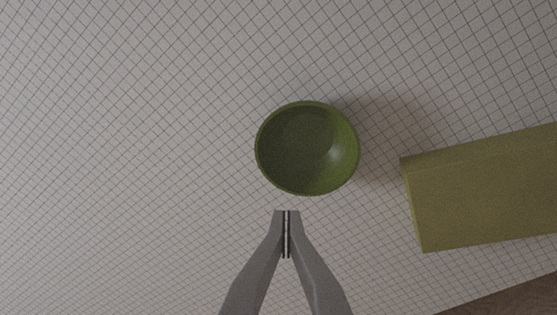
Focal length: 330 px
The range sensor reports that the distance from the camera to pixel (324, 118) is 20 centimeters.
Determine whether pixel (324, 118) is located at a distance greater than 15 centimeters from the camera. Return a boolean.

true

